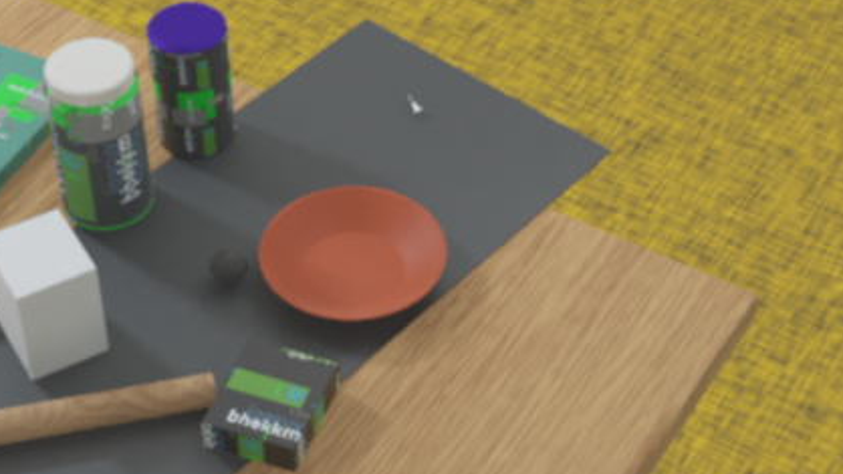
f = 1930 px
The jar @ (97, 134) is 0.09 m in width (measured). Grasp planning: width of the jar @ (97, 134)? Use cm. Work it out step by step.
Actual span = 9.0 cm (as stated)
There's nothing to calculate: the width is 9.0 cm.
